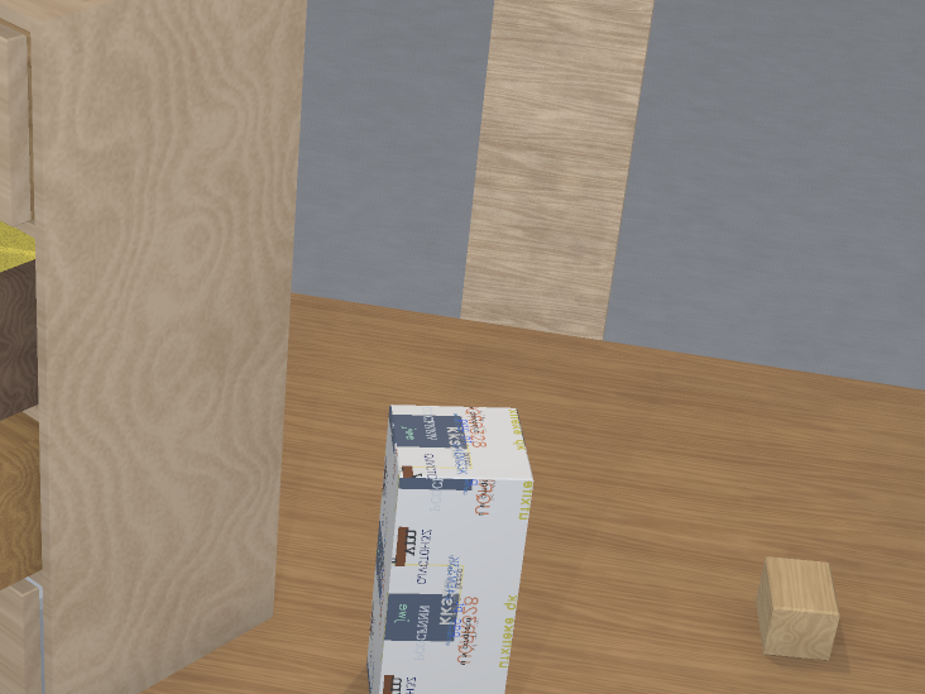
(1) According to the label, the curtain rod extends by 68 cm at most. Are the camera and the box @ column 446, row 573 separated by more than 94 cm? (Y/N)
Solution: Y
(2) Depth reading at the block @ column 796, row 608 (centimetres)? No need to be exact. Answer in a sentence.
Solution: The depth of the block @ column 796, row 608 is 131 cm.
